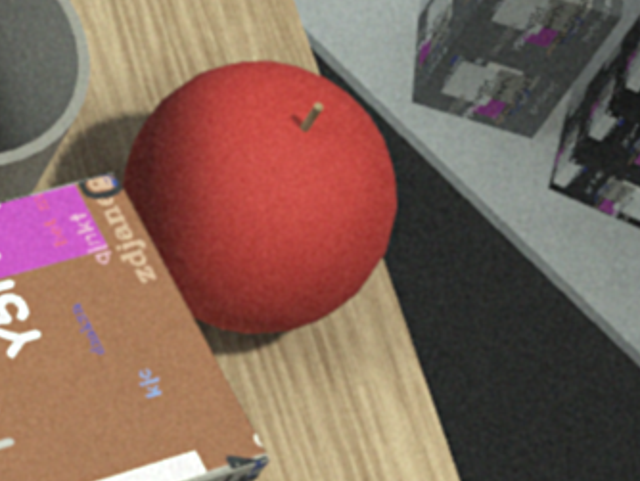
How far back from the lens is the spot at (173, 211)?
Approximately 103.4 centimeters.
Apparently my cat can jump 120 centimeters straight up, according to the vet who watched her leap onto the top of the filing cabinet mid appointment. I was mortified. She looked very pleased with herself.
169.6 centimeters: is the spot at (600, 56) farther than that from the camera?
Yes.
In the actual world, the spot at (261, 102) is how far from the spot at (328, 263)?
It comes to 4.6 centimeters.
